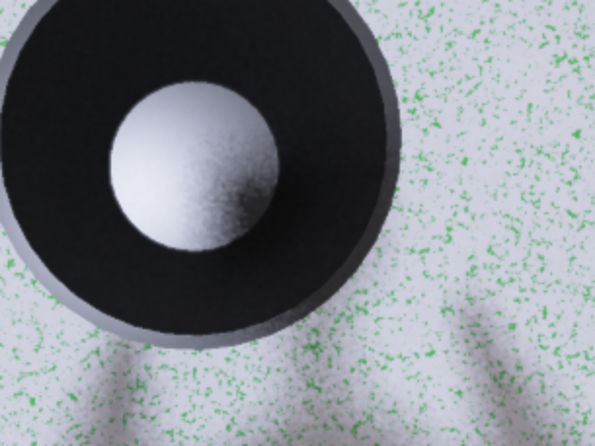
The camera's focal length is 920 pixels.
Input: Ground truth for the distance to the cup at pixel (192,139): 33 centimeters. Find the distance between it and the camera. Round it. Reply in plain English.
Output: The cup at pixel (192,139) is at a depth of 33 centimeters.
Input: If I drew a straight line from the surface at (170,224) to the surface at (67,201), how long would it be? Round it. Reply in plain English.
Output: Measured point to point, the surface at (170,224) and the surface at (67,201) are 8 centimeters apart.
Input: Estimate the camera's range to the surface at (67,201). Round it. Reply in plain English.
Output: The distance between the lens and the surface at (67,201) is 26 centimeters.
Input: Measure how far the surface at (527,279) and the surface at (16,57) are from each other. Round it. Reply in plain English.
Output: A straight line from the surface at (527,279) to the surface at (16,57) would be 21 centimeters long.
